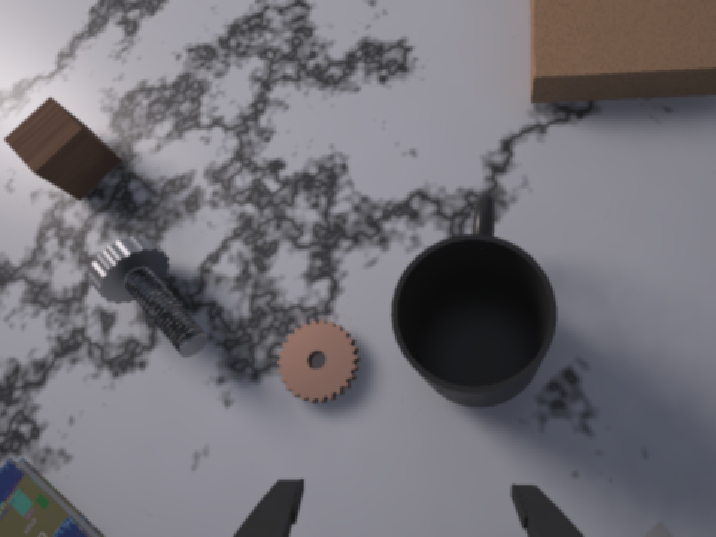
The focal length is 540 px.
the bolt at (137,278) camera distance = 36 cm
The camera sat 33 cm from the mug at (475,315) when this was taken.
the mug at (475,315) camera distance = 33 cm
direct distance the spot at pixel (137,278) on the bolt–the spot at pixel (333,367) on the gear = 14.3 cm
